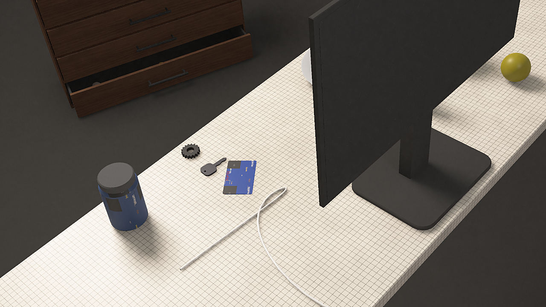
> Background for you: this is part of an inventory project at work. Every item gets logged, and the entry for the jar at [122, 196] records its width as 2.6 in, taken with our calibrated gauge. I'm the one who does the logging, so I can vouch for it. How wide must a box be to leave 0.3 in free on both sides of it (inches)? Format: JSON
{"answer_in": 3.2}
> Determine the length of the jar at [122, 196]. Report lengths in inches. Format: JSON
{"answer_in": 4.8}
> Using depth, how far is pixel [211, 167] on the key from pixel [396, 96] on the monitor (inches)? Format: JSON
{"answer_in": 16.8}
